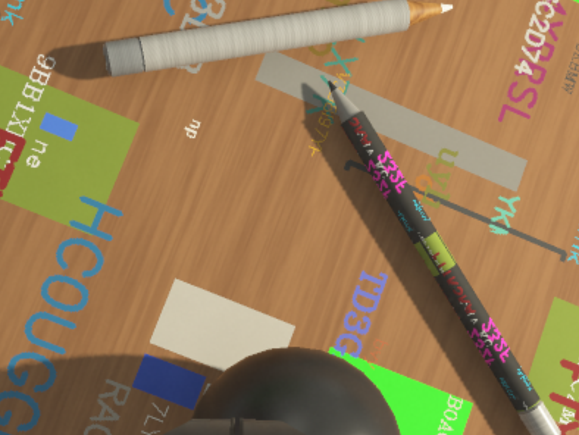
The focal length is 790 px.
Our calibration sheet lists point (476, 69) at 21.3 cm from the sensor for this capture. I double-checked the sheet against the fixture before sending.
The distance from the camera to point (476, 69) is 21.3 cm.
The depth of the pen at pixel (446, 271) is 19.6 cm.
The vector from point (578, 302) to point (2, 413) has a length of 14.7 cm.
